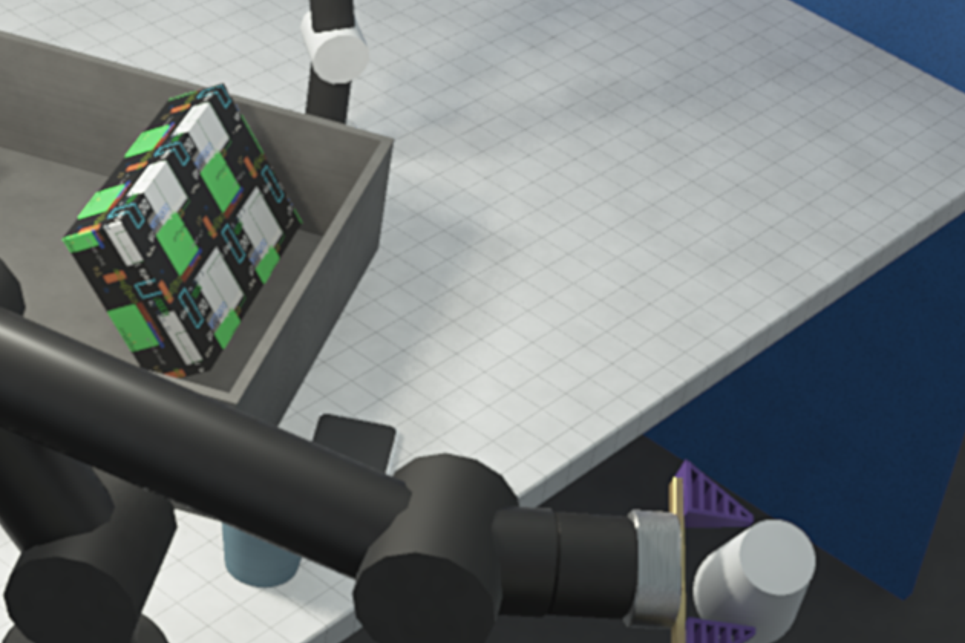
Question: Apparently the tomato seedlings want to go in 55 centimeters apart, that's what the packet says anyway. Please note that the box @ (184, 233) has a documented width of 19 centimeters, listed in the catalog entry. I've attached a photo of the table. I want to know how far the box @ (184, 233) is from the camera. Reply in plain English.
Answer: The camera is 240 centimeters from the box @ (184, 233).

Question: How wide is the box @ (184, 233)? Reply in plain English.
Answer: 19 centimeters

